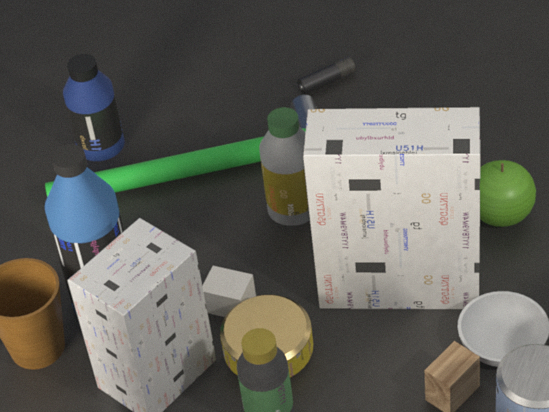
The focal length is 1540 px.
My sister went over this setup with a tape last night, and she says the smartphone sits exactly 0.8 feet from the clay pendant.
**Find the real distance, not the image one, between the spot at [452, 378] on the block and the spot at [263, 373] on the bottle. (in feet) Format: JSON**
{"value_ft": 0.6}

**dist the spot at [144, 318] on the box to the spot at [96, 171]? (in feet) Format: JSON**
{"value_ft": 1.2}

